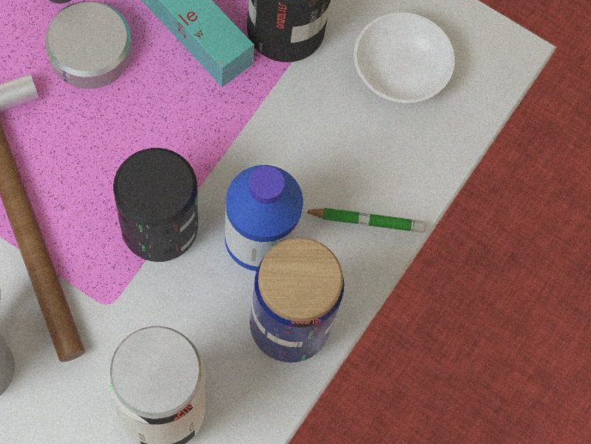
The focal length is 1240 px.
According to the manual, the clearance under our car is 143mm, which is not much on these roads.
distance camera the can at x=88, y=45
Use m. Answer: 1.214 metres
